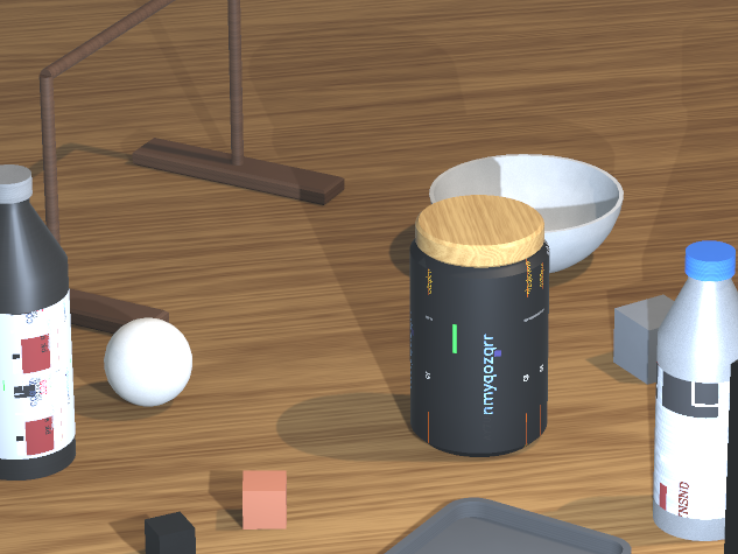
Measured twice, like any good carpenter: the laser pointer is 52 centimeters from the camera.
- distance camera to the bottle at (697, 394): 246 centimeters.
